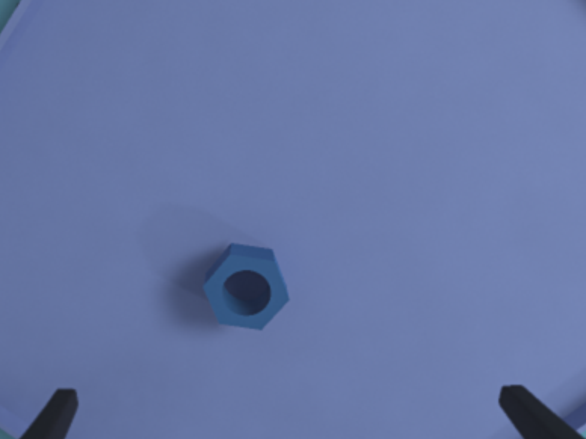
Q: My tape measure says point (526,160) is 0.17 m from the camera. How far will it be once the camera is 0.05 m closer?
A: 0.12 m
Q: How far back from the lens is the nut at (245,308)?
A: 0.165 m
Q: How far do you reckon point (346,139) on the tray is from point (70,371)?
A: 0.134 m
